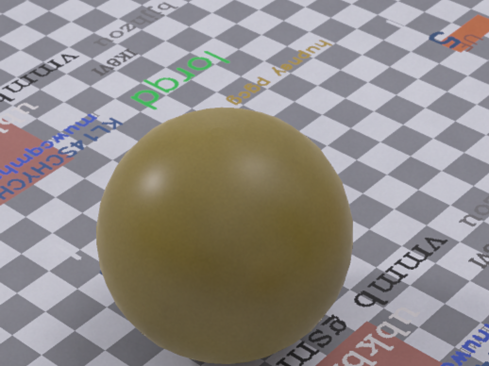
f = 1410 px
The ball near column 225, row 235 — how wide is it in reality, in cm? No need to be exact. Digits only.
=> 7
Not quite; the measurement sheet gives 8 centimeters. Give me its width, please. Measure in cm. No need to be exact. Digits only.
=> 8
